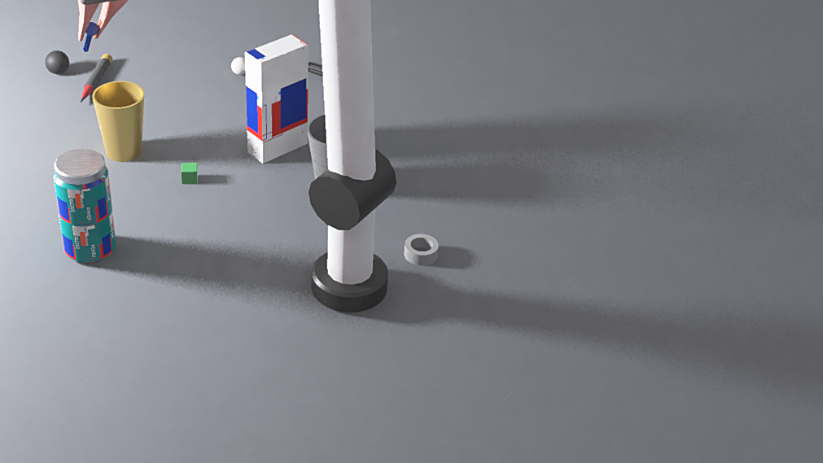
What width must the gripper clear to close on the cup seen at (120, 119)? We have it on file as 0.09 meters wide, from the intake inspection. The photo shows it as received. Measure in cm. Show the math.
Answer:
Physical size = 9.0 cm (as stated)
No estimate is needed, so the answer is 9.0 cm.
